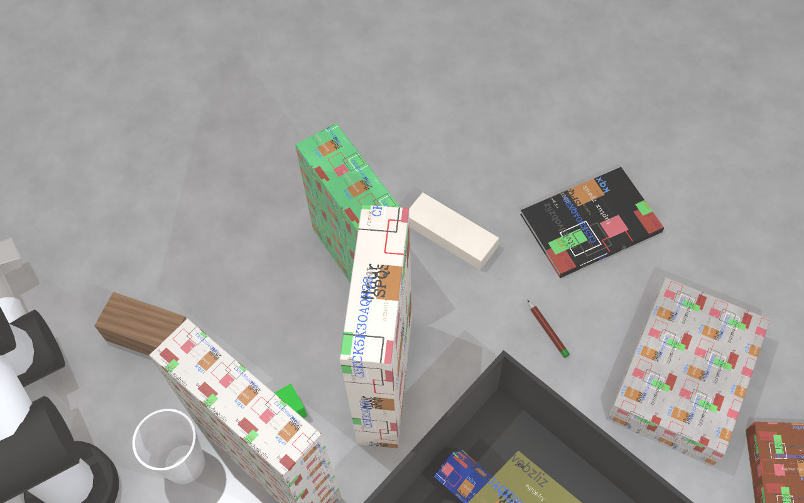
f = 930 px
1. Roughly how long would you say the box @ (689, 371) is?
About 0.21 m.
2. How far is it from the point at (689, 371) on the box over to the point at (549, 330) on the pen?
Around 0.19 m.
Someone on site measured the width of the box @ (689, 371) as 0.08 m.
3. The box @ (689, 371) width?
It's 0.08 m, as stated.
